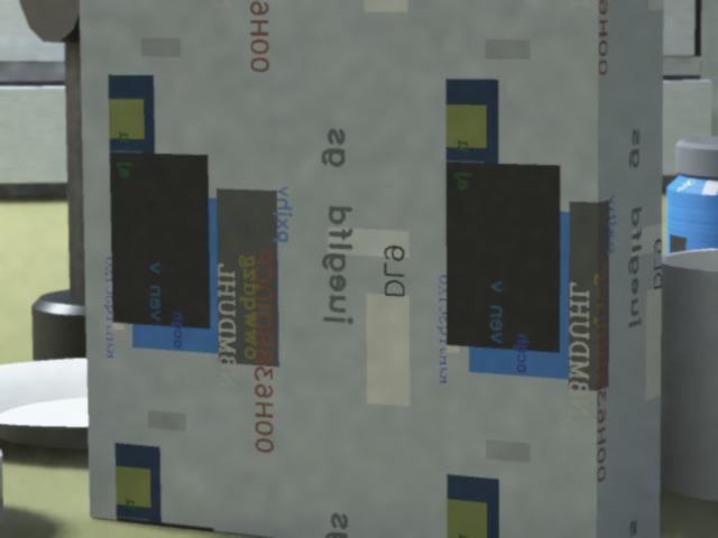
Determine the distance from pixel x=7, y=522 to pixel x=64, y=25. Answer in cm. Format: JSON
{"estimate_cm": 37.2}
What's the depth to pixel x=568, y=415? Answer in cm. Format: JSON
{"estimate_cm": 77.1}
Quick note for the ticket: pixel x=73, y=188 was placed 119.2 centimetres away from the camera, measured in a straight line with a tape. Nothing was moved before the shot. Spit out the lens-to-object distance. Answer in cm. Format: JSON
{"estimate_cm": 119.2}
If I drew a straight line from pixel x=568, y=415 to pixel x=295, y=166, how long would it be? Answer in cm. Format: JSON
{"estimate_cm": 12.5}
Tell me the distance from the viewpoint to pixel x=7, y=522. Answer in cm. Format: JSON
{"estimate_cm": 85.6}
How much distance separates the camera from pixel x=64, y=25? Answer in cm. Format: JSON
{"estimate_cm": 116.4}
